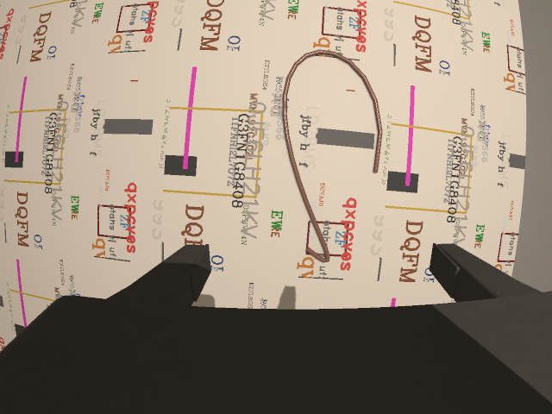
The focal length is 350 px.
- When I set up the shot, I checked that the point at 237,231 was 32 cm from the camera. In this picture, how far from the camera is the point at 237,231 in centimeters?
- 32 cm
